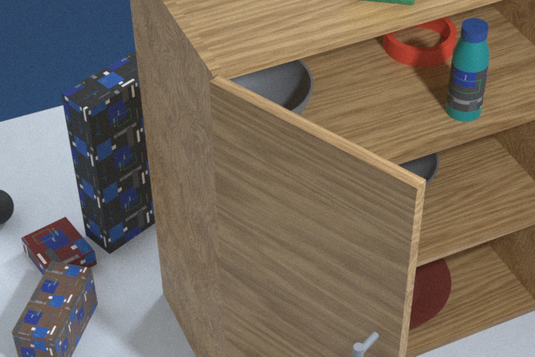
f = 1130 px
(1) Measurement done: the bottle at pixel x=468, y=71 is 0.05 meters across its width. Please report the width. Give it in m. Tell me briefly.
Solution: 0.05 meters wide.
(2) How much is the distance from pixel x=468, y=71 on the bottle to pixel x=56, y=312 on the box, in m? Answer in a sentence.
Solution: I get 0.8 meters.
